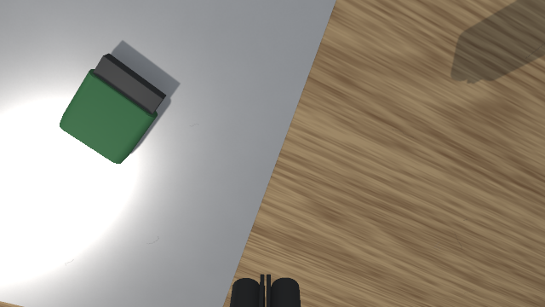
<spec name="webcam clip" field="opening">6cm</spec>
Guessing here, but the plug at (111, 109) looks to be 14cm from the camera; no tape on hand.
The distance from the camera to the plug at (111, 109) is 18cm.
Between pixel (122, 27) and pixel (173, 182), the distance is 8cm.
